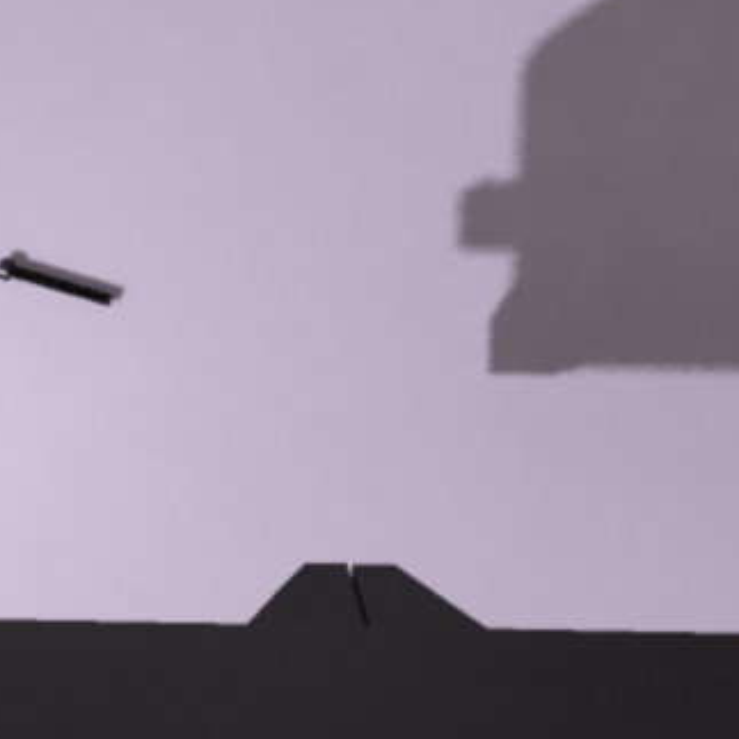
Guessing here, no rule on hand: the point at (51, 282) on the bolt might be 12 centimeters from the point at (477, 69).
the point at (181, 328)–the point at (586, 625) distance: 11 centimeters
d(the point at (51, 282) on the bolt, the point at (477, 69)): 9 centimeters
